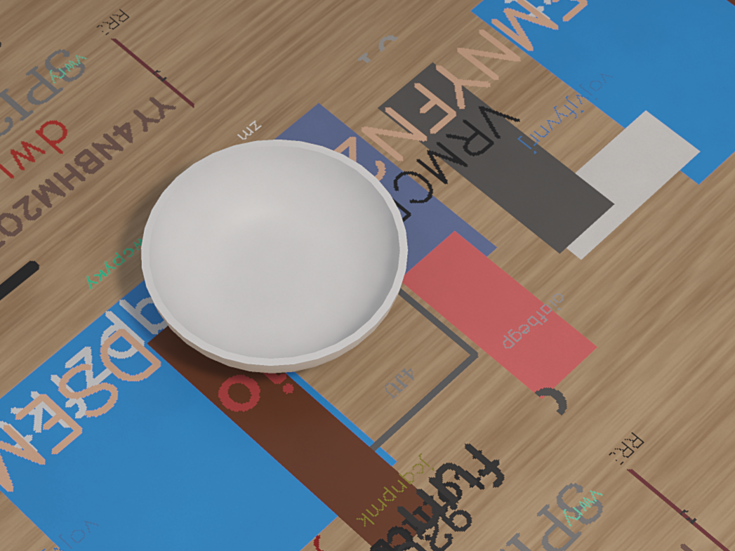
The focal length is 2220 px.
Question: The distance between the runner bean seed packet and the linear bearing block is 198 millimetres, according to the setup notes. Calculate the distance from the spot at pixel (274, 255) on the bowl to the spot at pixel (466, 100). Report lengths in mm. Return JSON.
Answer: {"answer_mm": 111}

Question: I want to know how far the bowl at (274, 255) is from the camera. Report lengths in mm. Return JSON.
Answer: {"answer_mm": 883}

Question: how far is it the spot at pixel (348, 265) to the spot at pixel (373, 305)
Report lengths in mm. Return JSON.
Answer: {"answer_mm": 27}

